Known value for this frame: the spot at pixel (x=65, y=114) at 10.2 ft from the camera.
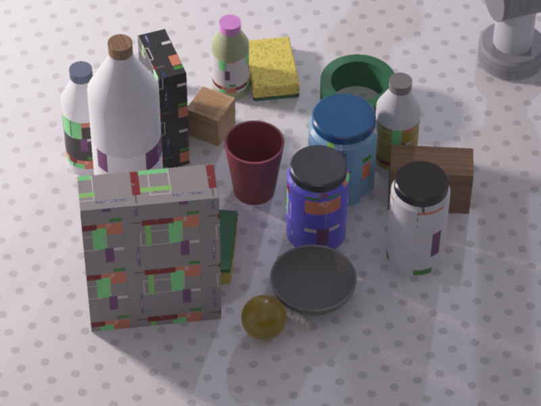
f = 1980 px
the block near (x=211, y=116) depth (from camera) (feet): 10.5
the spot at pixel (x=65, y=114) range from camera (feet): 10.2
